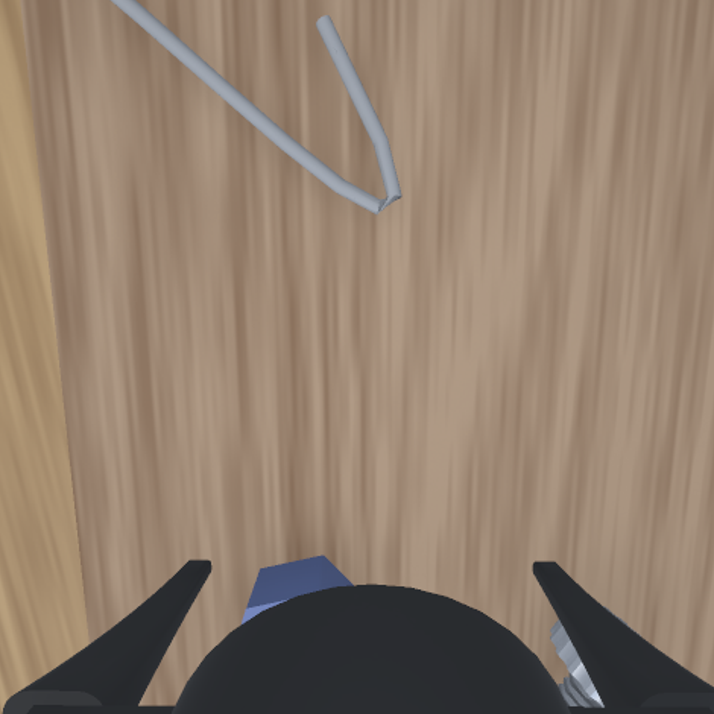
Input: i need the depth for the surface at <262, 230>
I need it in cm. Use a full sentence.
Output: The surface at <262, 230> sits 14.4cm from the camera.
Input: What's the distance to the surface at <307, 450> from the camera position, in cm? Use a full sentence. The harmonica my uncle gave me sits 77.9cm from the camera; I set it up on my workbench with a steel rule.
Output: The distance from the camera to the surface at <307, 450> is 15.4cm.
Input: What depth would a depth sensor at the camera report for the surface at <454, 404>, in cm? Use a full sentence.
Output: Relative to the camera, the surface at <454, 404> sits at a depth of 15.2cm.
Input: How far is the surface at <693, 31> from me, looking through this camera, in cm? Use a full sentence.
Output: The camera sees the surface at <693, 31> at a depth of 13.4cm.
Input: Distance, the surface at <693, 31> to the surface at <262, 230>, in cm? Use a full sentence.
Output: Between the surface at <693, 31> and the surface at <262, 230>, the distance is 14.1cm.
